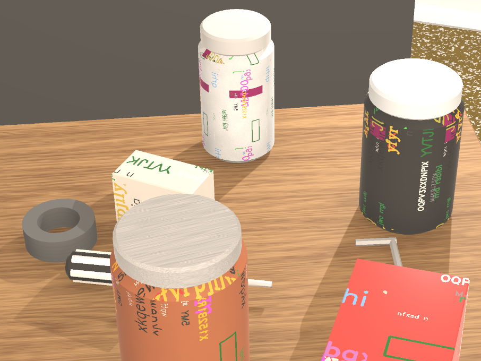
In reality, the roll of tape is 5.3 cm wide.
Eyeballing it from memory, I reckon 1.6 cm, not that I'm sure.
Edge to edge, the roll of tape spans 5.3 cm.
